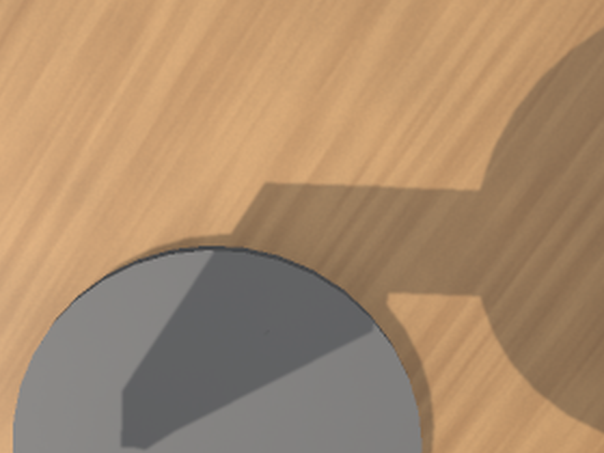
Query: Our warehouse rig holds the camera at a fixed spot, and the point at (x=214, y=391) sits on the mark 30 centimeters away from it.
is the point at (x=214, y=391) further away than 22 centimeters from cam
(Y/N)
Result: Y
